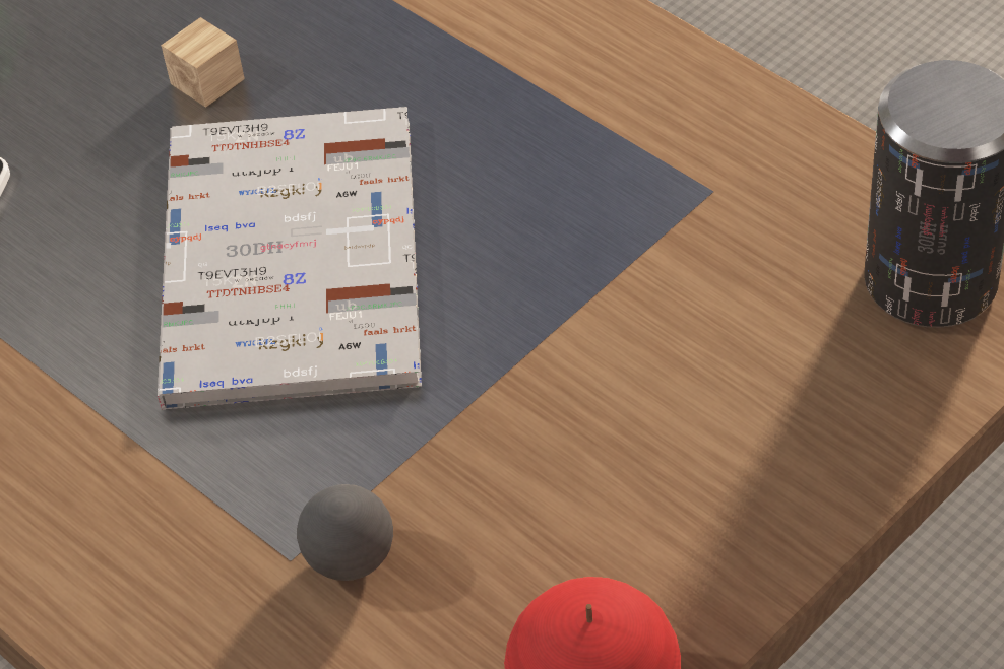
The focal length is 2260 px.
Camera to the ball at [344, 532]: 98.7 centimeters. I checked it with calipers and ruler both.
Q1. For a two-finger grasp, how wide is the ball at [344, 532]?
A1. 4.2 centimeters

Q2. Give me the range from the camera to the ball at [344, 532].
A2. It's 98.7 centimeters, as stated.

